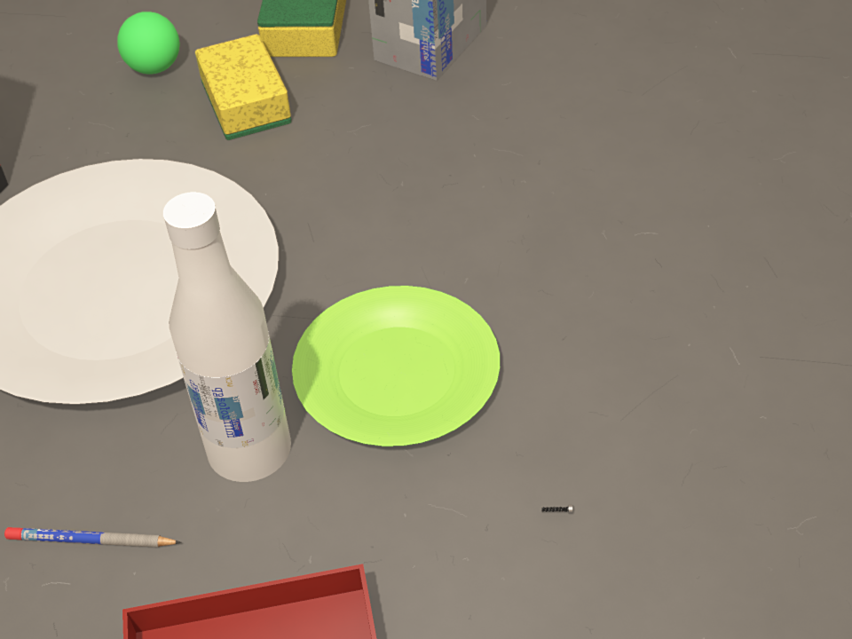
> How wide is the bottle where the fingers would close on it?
5.8 cm
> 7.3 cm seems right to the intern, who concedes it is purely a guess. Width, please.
5.8 cm
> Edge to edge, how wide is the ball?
5.5 cm
